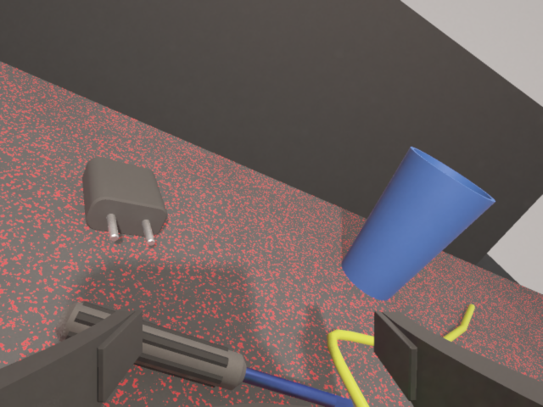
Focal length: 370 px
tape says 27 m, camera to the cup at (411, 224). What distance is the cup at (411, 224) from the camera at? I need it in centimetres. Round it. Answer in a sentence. That 27 m doesn't fit this picture. I'd estimate 27 centimetres.
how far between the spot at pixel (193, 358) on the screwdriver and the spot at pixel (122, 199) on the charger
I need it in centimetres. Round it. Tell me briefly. Looks like 9 centimetres.
